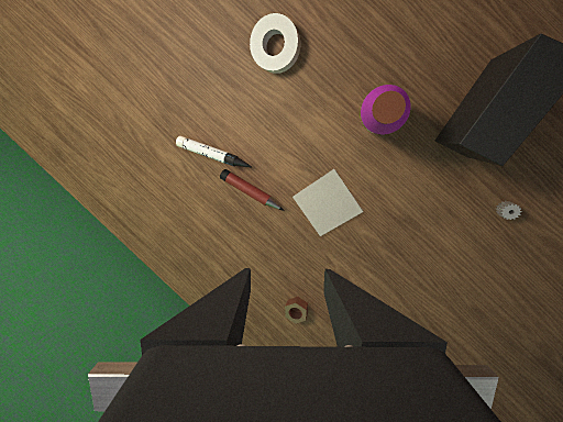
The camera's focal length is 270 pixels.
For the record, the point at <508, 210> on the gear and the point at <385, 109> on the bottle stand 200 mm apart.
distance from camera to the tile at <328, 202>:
359 mm.
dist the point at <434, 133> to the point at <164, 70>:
362 mm.
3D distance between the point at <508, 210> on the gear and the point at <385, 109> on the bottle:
200 mm.
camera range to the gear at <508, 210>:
295 mm.
